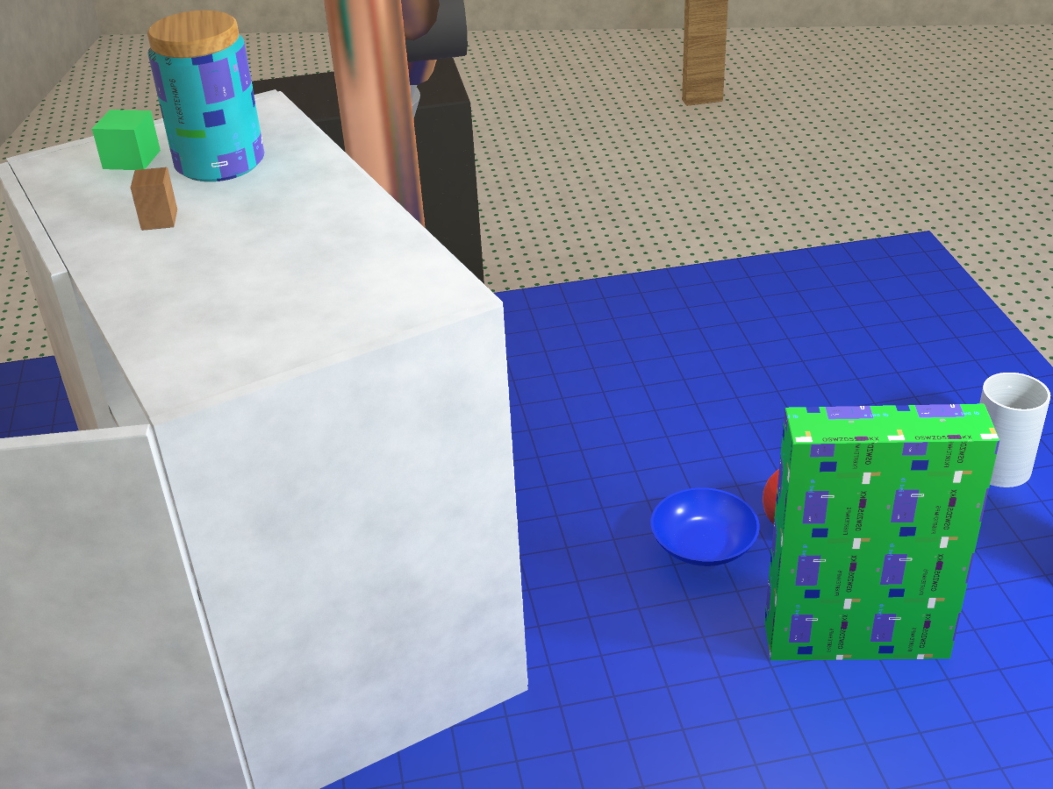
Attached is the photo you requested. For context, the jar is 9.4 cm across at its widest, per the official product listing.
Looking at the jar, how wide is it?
9.4 cm, as you mentioned.

